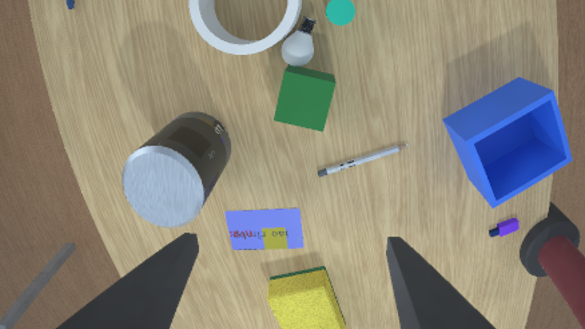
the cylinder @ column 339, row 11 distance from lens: 28.9 centimeters
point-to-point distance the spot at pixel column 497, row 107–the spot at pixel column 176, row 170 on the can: 28.8 centimeters
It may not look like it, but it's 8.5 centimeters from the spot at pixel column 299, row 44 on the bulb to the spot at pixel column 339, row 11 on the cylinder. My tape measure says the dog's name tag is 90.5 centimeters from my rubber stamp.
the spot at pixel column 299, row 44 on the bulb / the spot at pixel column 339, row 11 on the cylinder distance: 8.5 centimeters
